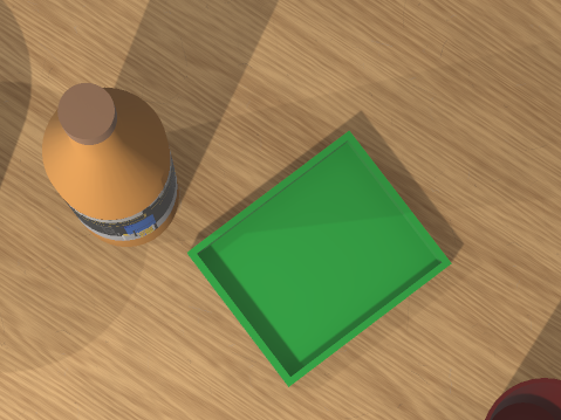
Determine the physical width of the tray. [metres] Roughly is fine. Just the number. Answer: 0.15
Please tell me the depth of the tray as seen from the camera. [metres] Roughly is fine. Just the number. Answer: 1.08
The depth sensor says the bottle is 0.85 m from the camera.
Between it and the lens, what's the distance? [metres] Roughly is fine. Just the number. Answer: 0.85
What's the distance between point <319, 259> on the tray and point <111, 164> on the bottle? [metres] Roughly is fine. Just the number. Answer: 0.26
